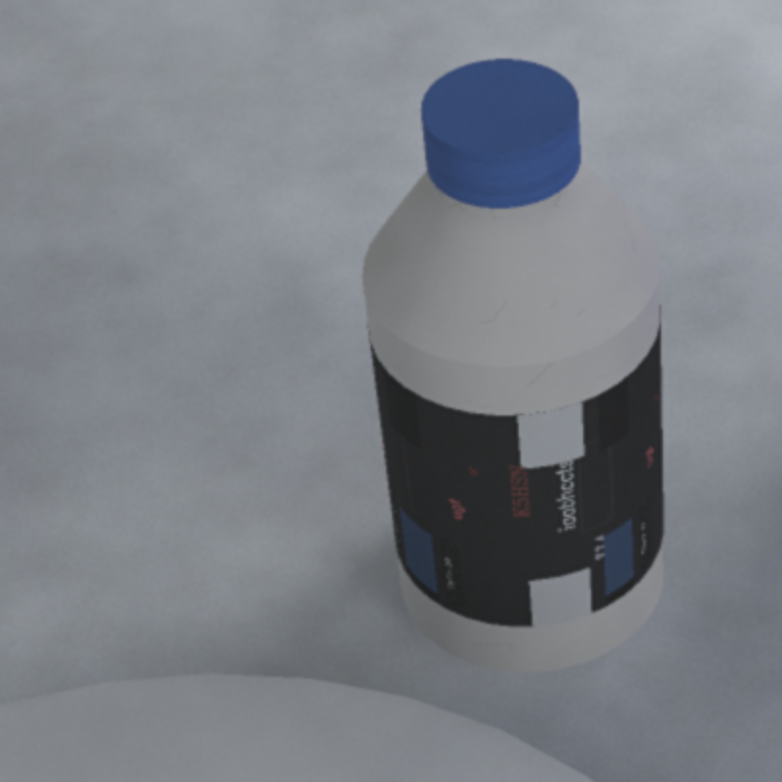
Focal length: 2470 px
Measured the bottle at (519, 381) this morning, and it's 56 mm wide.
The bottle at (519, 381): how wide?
56 mm

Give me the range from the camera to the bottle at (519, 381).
469 mm

